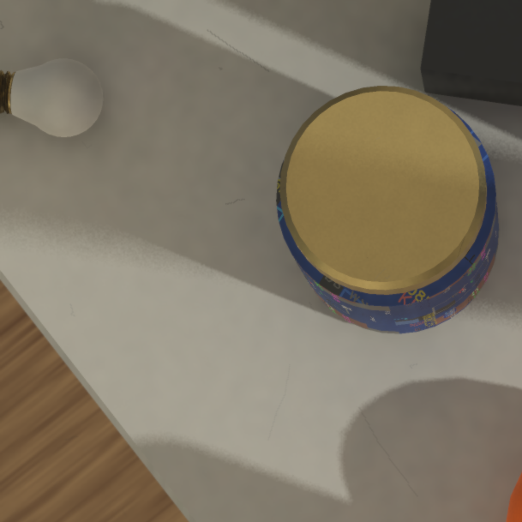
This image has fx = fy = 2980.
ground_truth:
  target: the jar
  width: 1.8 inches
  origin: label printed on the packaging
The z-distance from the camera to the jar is 24.1 inches.
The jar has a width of 1.8 inches.
